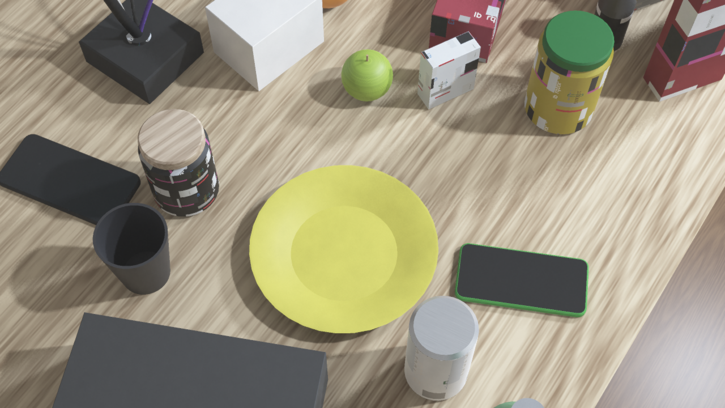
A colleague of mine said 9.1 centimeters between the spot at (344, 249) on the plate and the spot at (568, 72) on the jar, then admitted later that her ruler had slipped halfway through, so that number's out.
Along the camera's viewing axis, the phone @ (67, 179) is 116.7 centimeters out.
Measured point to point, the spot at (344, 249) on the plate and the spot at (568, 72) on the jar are 31.4 centimeters apart.
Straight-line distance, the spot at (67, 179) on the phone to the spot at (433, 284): 43.6 centimeters.
